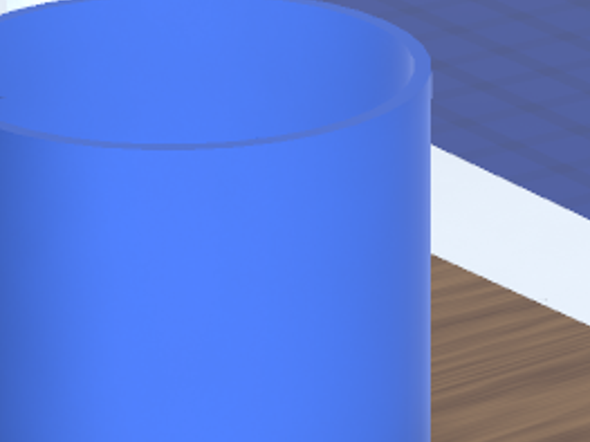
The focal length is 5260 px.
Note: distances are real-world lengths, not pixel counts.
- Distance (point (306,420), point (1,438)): 5.3 centimetres.
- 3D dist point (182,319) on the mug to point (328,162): 3.6 centimetres.
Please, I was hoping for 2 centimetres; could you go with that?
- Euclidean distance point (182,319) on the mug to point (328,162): 3.6 centimetres.
